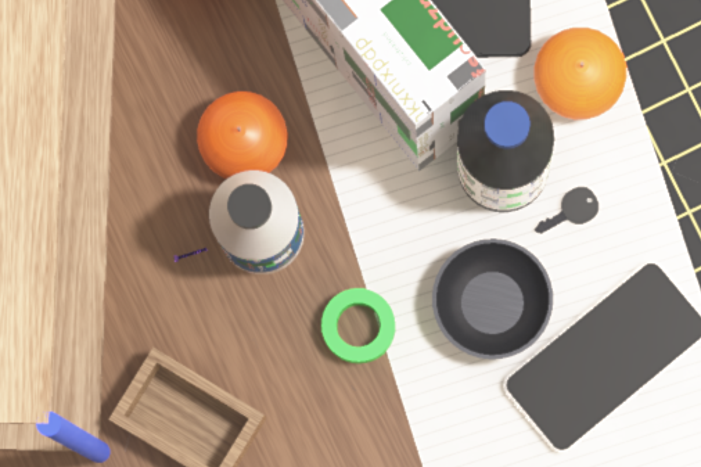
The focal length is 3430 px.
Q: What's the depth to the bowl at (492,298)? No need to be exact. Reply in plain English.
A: The camera sees the bowl at (492,298) at a depth of 2.5 m.
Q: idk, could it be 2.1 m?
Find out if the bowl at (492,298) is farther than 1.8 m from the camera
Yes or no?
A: yes
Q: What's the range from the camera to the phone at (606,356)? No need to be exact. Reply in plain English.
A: The phone at (606,356) sits 2.5 m from the camera.
